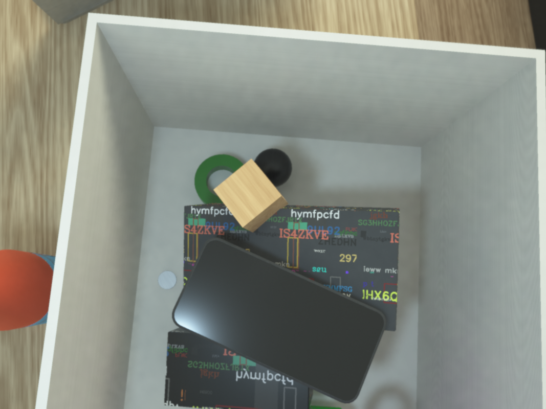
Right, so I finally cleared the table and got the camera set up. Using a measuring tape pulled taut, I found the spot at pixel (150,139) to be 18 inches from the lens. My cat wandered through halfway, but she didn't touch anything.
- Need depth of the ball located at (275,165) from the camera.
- It's 17.2 inches away.
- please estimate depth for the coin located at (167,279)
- It's 17.6 inches away.
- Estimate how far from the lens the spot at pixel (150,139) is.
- Depth: 18 inches.
